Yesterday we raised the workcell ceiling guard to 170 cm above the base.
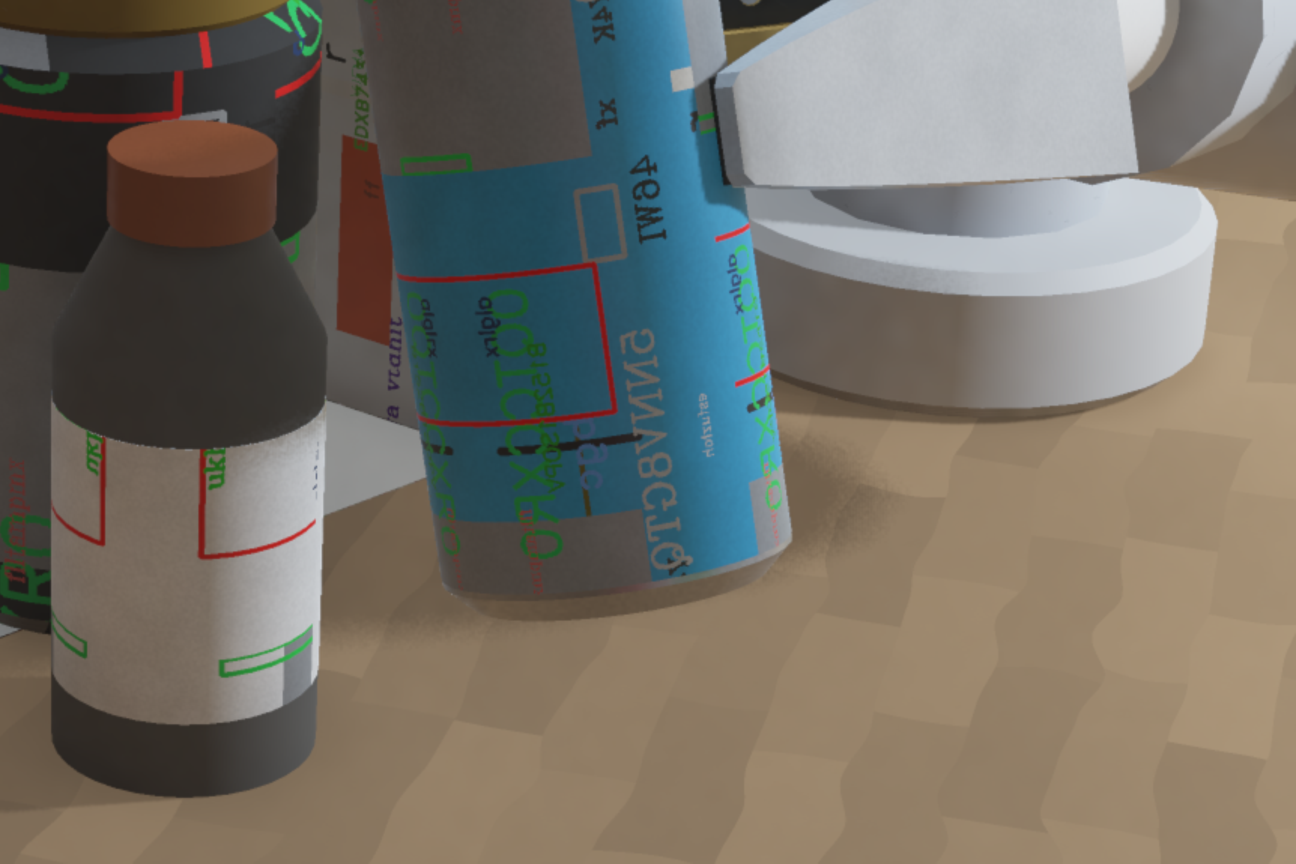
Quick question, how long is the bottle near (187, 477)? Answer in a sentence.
Along its longest axis, the bottle near (187, 477) measures 12.3 cm.

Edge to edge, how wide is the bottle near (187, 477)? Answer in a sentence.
The physical width of the bottle near (187, 477) comes out to 4.9 cm.

